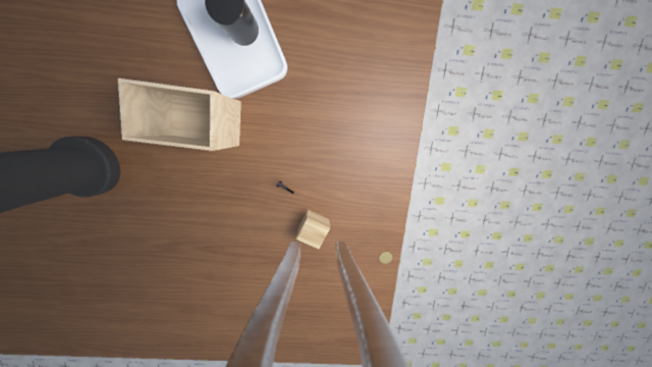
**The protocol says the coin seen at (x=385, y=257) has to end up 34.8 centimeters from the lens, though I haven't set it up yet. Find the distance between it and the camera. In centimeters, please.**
39.8 centimeters

